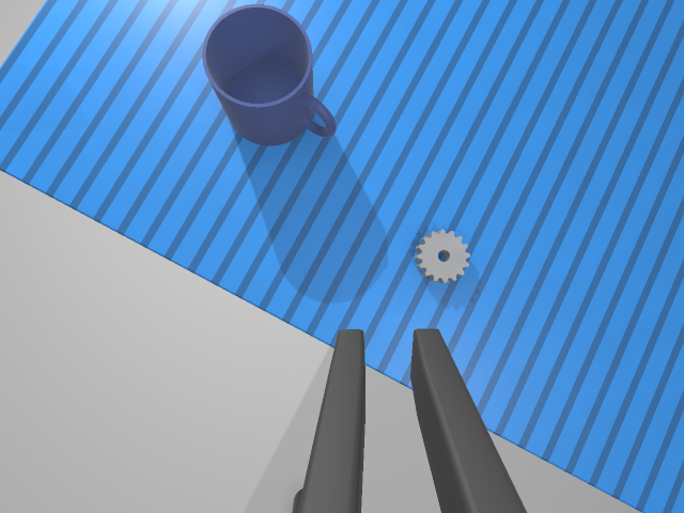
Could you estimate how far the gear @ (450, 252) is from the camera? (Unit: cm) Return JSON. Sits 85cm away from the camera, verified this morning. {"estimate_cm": 85}
